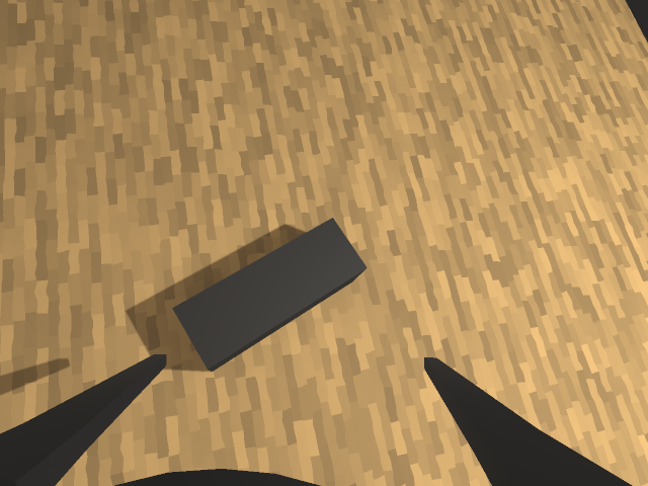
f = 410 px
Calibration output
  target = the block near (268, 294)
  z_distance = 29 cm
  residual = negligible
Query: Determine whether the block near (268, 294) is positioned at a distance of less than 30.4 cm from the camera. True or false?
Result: true
